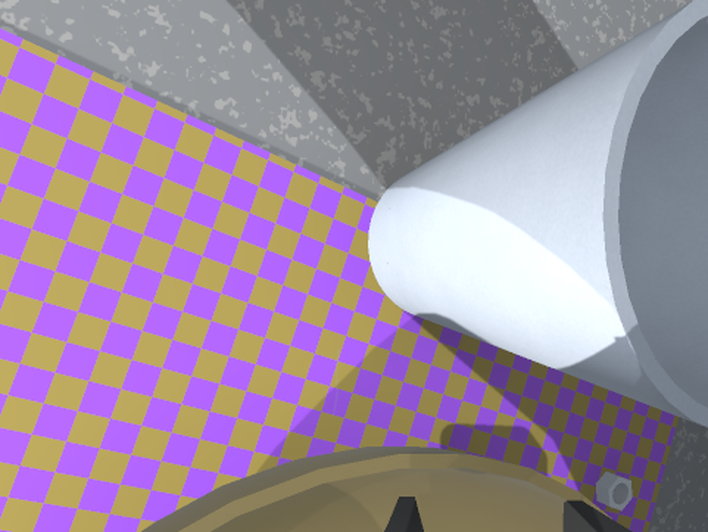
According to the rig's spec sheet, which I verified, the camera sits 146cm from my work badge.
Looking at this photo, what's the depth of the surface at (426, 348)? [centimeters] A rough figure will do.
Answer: Estimated at 19cm.
